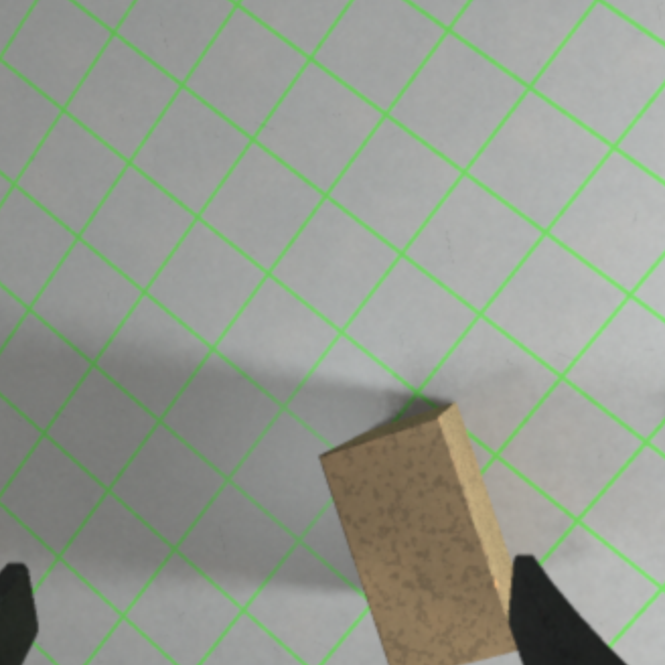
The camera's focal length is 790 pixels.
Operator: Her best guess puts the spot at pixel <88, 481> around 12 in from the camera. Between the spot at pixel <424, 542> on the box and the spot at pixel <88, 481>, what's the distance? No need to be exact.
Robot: Roughly 8 in
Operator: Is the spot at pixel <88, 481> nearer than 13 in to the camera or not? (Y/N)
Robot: N
